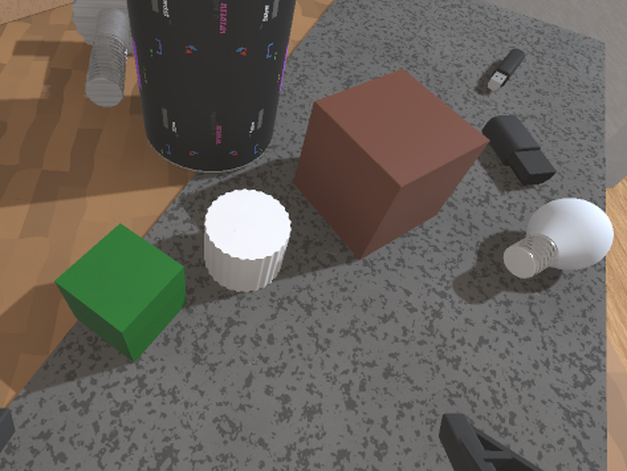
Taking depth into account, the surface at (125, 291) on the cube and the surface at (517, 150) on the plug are 23 cm apart.
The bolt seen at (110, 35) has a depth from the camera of 24 cm.
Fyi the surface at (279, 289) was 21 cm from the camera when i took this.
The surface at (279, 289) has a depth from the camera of 21 cm.
